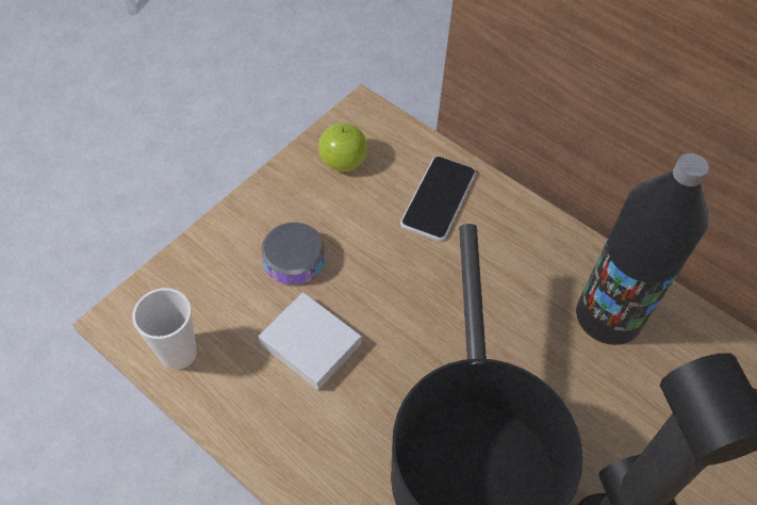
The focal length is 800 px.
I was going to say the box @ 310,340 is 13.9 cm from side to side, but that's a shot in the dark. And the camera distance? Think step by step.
Actual size ≈ 10.4 cm
Edge pixels: (279, 315), (341, 364)
Size in the image = sqrt((341 - 279)^2 + (364 - 315)^2) = 79 px
Distance from the camera = focal length * actual size / size in the image = 800 * 10.4 / 79 = 105.3 cm
